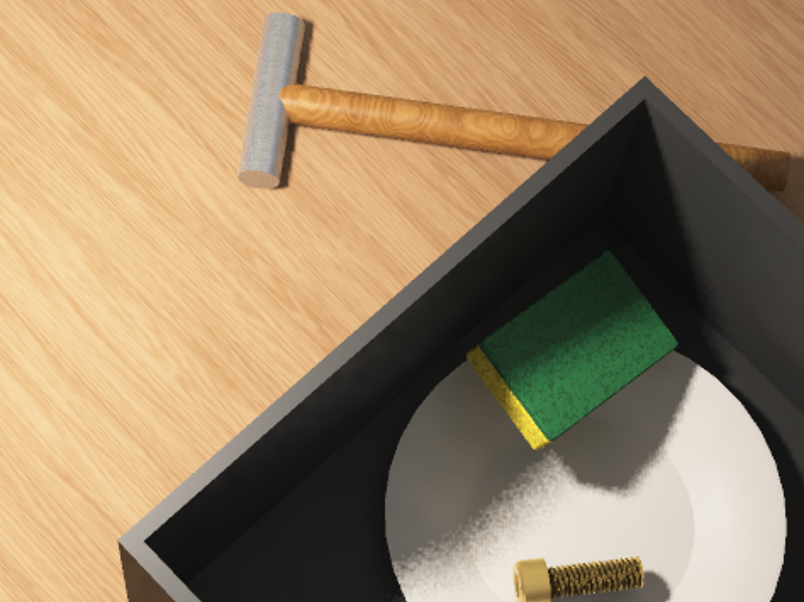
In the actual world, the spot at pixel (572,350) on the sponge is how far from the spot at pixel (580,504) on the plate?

0.1m

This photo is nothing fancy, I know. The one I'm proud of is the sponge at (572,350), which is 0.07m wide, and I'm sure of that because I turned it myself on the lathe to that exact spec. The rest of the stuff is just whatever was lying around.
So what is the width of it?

0.07m

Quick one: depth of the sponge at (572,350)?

1.35m

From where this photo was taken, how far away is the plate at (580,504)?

1.39m

